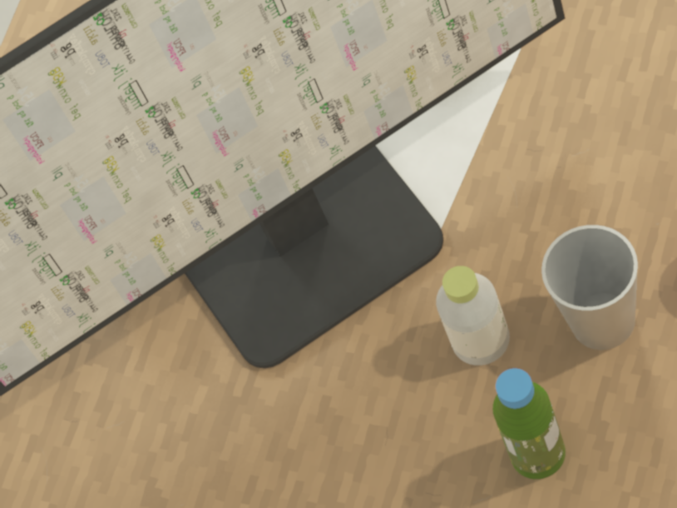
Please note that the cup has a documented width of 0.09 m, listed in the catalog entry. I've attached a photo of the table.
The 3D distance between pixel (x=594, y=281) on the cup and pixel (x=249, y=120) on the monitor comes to 0.39 m.
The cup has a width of 0.09 m.
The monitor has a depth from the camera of 2.07 m.
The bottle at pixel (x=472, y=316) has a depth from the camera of 2.11 m.
